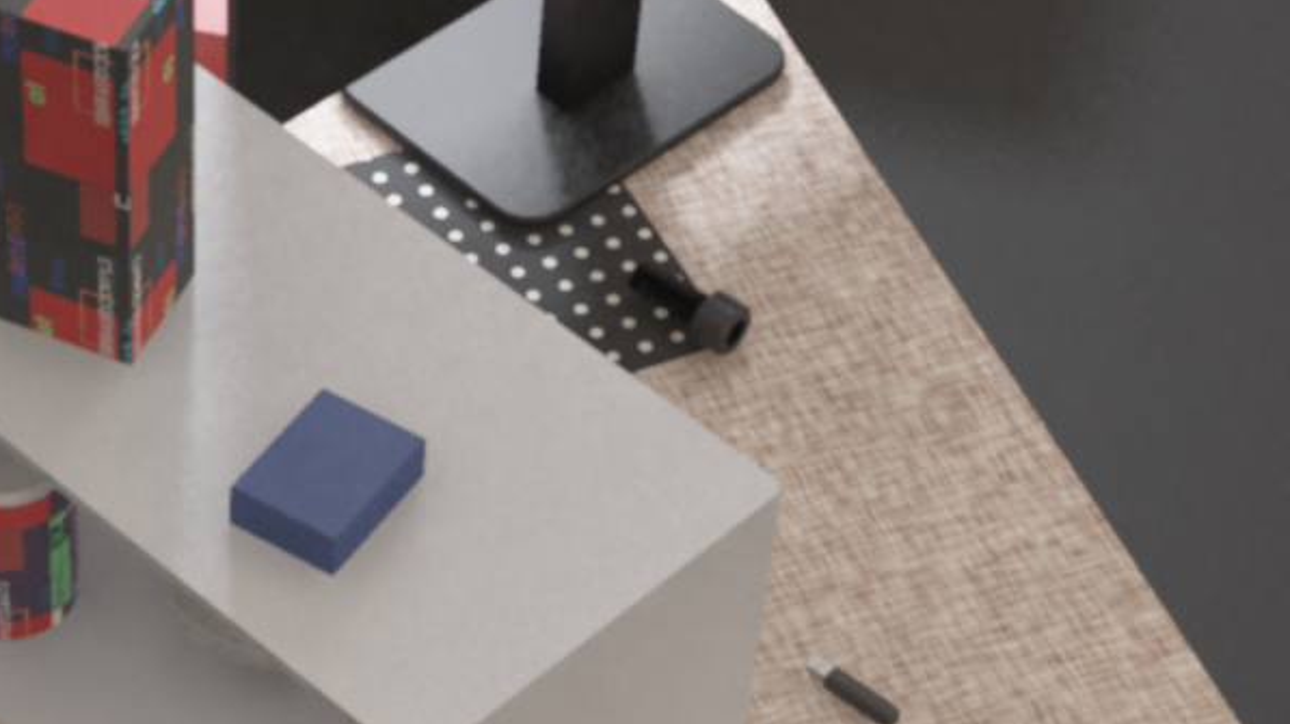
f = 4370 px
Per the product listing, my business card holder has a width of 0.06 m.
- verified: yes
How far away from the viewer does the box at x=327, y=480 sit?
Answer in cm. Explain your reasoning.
True size ≈ 8.0 cm
Edges: (270, 544), (383, 418)
Size in the image = sqrt((383 - 270)^2 + (544 - 418)^2) = 169 px
Depth = focal length * true size / size in the image = 4370 * 8.0 / 169 = 206.9 cm
